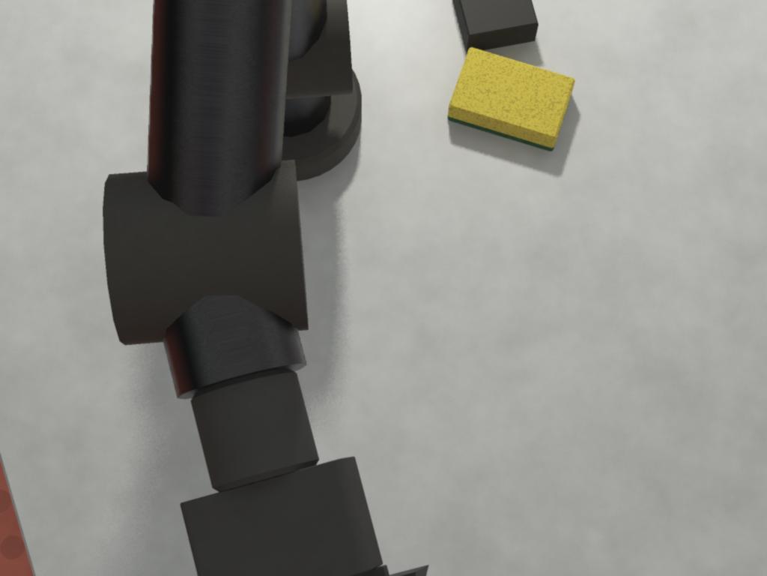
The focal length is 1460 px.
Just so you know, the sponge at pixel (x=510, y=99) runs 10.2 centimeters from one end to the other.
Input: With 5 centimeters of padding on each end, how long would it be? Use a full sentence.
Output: That would be 20.2 centimeters.
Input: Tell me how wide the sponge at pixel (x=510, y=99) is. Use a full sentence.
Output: The true width of the sponge at pixel (x=510, y=99) is 7 centimeters.
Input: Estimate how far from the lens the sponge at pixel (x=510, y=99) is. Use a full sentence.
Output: Along the camera's viewing axis, the sponge at pixel (x=510, y=99) is 133 centimeters out.
